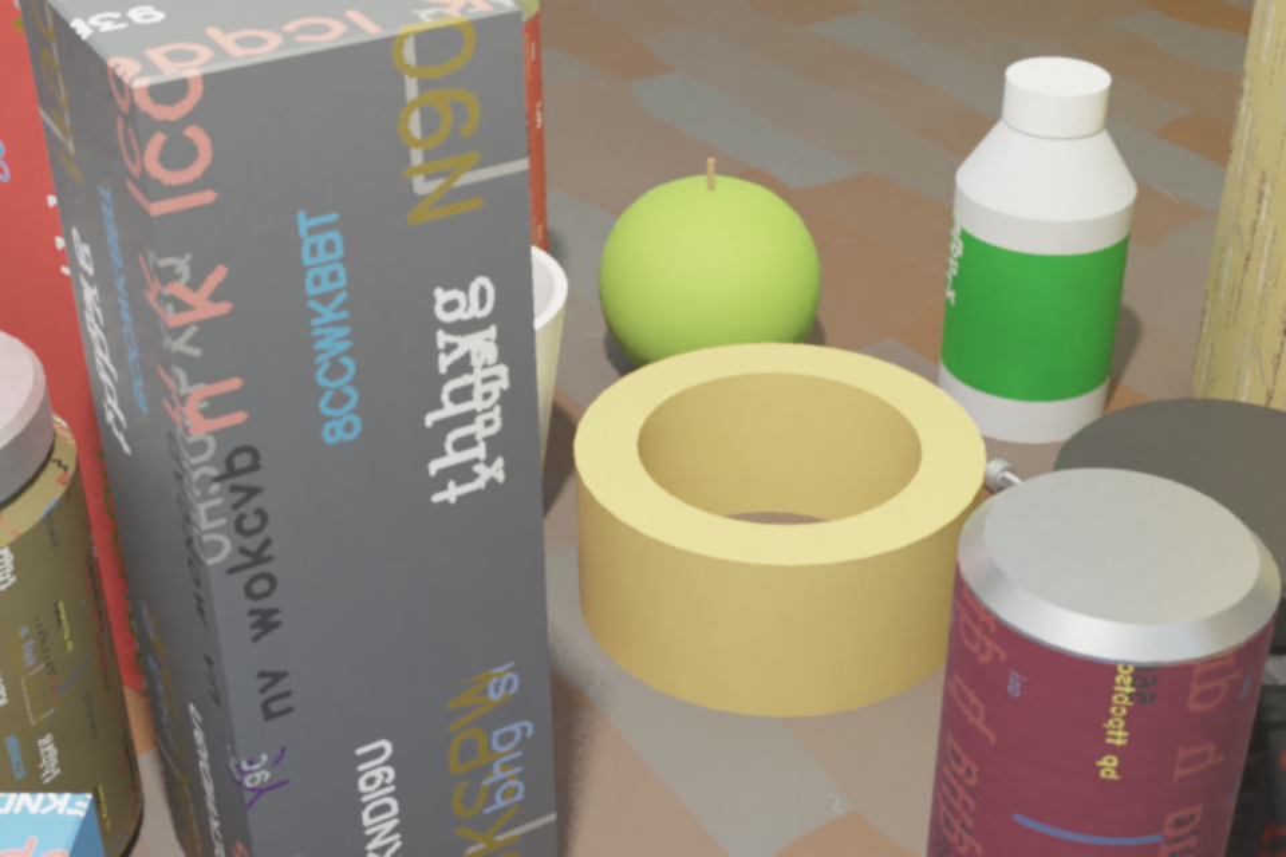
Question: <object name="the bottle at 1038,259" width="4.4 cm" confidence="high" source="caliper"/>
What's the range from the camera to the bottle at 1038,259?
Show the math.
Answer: Actual span = 4.4 cm, as given
Endpoints: (952, 240), (1125, 259)
Span in pixels = √((1125 − 952)² + (259 − 240)²) = 174 px
Focal length ≈ 1880 px
Distance = focal length × actual span / span in pixels = 1880 × 4.4 / 174 = 47.5 cm
